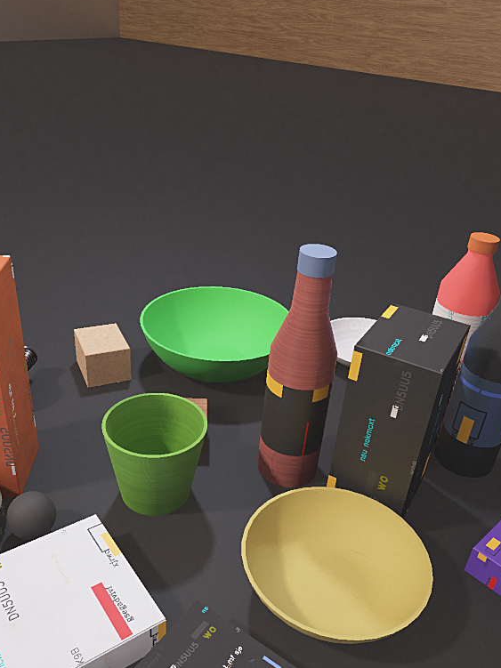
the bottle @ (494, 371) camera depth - 55.6 cm
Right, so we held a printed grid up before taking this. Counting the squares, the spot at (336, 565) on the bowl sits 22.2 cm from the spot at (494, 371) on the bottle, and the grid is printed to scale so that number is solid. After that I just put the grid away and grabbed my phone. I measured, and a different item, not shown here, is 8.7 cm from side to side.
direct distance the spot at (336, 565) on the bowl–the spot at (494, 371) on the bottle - 22.2 cm
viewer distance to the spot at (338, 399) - 70.6 cm
